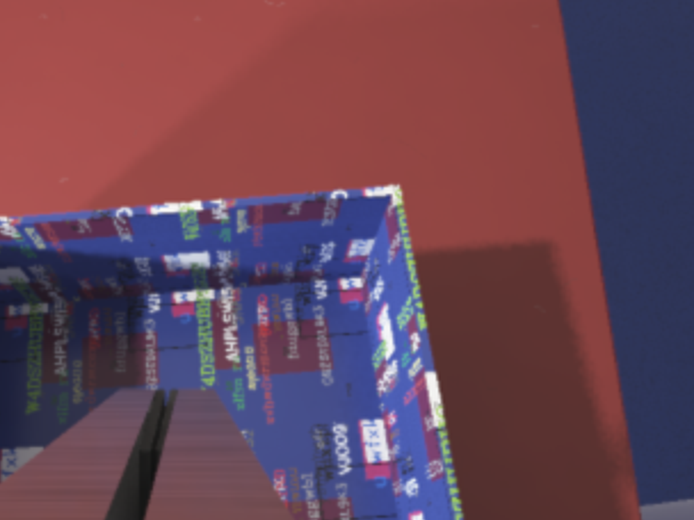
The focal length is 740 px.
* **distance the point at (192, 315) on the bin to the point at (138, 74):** 13.8 centimeters
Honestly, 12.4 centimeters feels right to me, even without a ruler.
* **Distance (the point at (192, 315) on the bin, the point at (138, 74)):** 13.8 centimeters
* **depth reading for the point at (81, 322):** 31.5 centimeters
